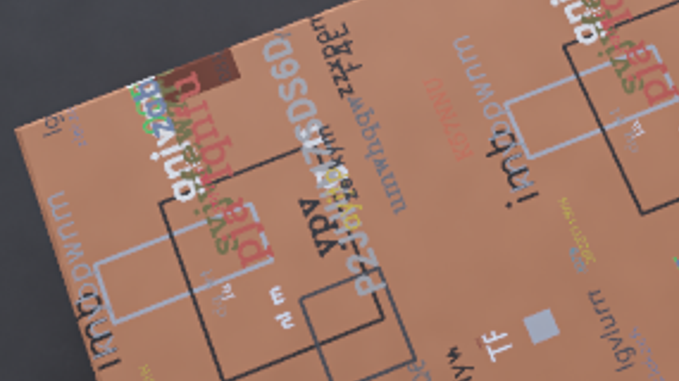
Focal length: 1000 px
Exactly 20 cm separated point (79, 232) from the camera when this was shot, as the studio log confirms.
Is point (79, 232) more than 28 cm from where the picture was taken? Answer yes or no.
No
